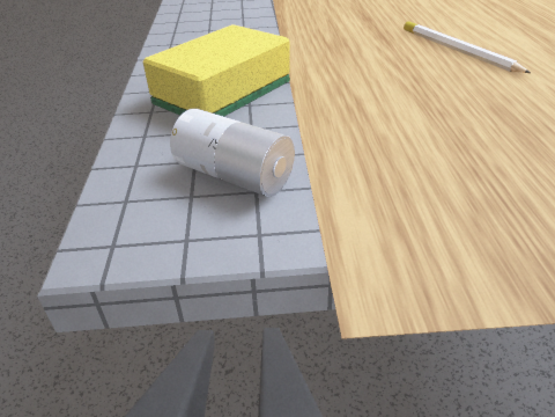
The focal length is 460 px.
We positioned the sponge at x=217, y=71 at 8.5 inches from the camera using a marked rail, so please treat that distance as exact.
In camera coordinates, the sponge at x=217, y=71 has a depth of 8.5 inches.
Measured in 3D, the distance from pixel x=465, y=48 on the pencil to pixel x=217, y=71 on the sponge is 6.2 inches.
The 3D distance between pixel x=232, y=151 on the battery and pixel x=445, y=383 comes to 28.8 inches.
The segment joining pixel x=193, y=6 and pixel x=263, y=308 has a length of 12.5 inches.
